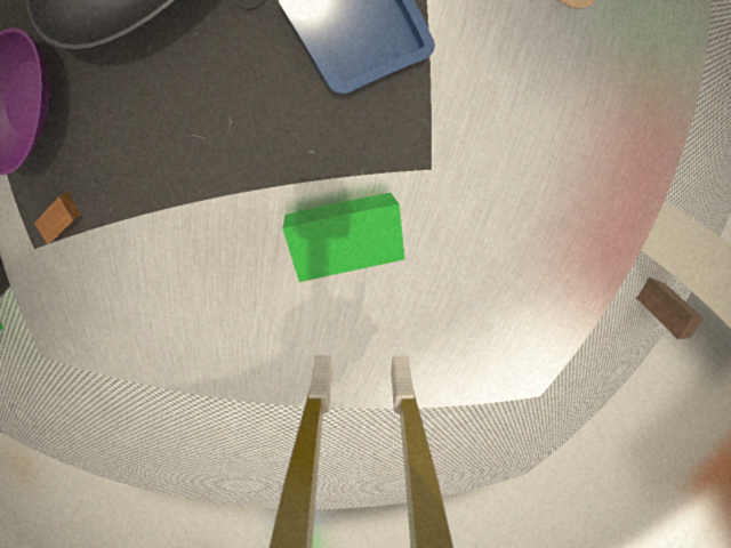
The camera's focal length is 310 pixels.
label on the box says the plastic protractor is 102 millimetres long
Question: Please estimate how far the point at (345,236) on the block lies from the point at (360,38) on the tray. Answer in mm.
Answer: Estimated: 149 millimetres.

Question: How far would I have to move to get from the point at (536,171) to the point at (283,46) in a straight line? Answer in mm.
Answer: They're about 242 millimetres apart.

